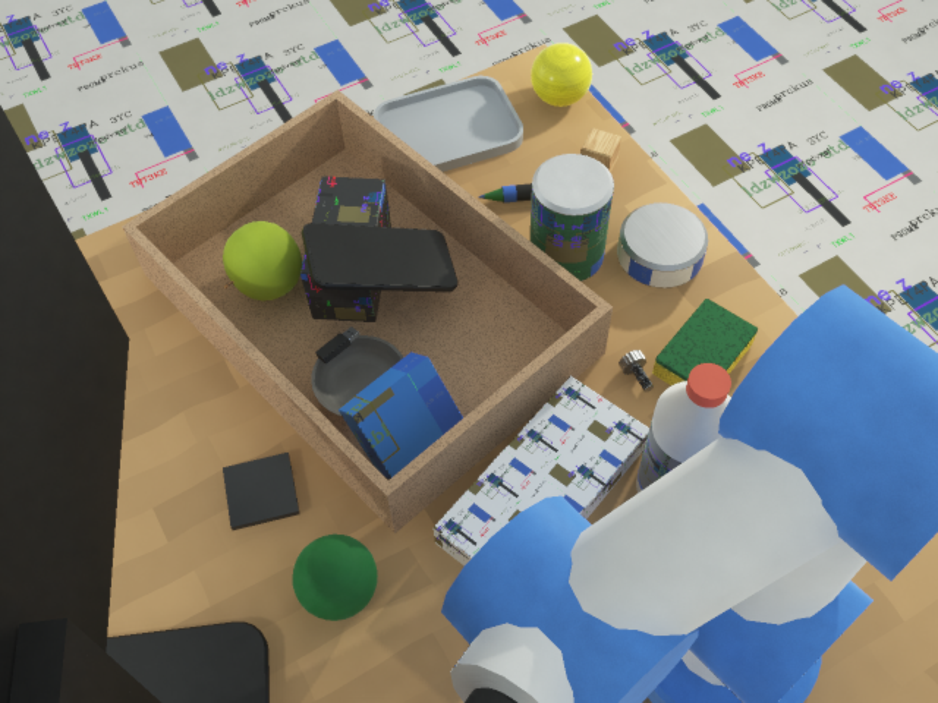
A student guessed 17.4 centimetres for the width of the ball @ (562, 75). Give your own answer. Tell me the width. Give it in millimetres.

Around 64 mm

